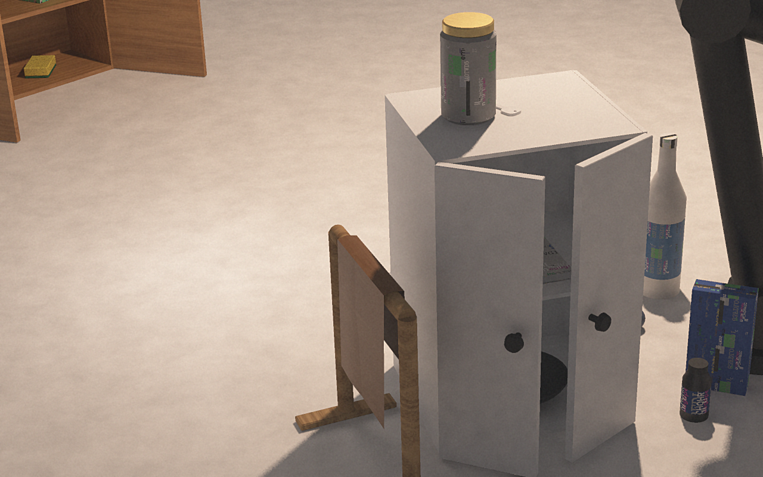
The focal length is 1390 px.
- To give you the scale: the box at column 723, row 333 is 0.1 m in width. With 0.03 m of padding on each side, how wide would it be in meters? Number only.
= 0.16
